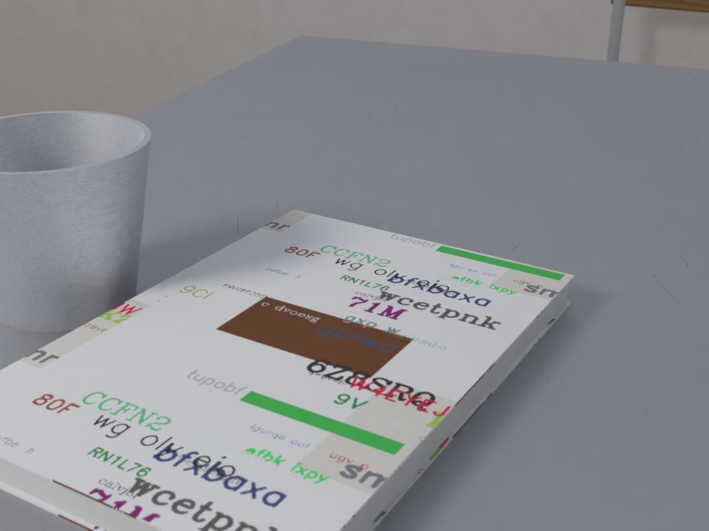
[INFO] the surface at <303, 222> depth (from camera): 50.2 centimetres
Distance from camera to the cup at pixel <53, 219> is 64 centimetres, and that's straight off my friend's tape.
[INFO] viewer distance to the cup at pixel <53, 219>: 64 centimetres
